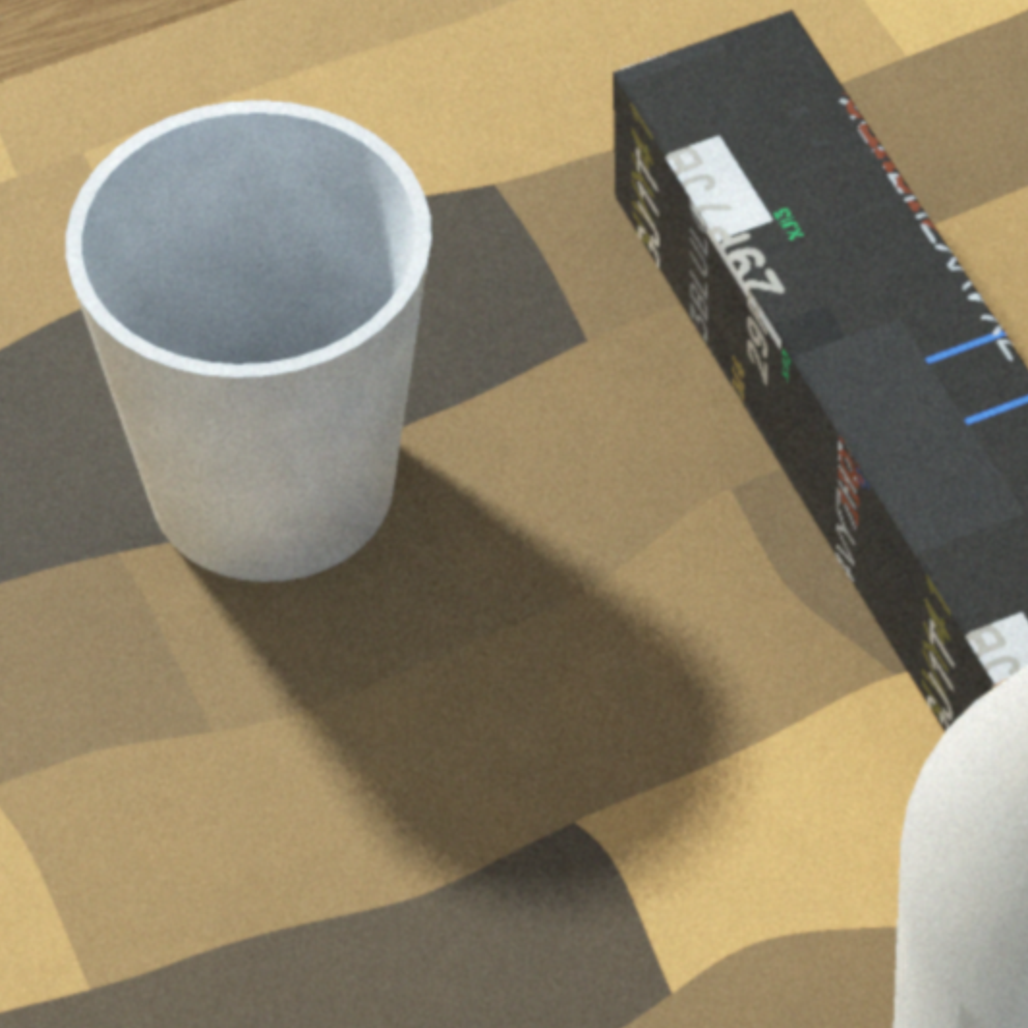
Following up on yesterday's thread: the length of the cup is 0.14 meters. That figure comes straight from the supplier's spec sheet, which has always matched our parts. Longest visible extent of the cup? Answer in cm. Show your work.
Actual size ≈ 14.0 cm, as given
No estimate is needed, so the answer is 14.0 cm.
